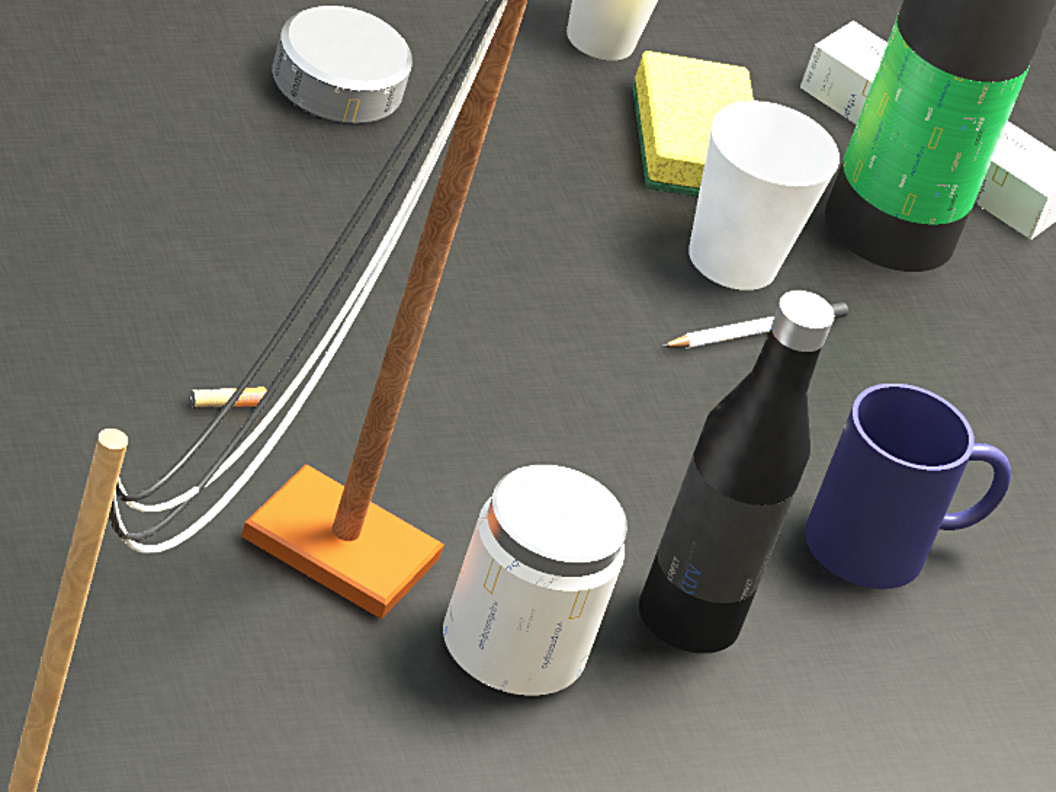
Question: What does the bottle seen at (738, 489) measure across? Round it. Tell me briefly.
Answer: 6 centimeters

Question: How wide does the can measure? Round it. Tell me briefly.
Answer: 8 centimeters

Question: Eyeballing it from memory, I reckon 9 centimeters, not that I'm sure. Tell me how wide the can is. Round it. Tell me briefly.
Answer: Something like 8 centimeters.

